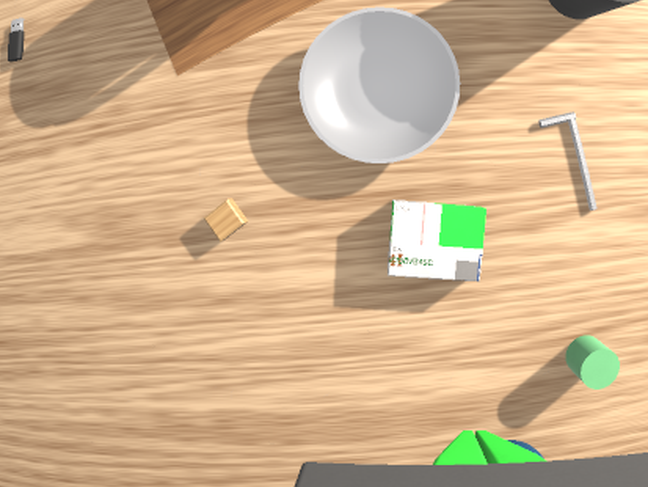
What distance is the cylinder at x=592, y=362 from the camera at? The depth is 34.9 centimeters.
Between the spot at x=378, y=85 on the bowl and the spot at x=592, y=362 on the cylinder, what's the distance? Roughly 25.9 centimeters in a straight line.
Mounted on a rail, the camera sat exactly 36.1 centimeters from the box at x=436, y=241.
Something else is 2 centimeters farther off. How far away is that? Going by the figure you gave, it's 38.1 centimeters.
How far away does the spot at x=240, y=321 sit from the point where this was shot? That's 41 centimeters.
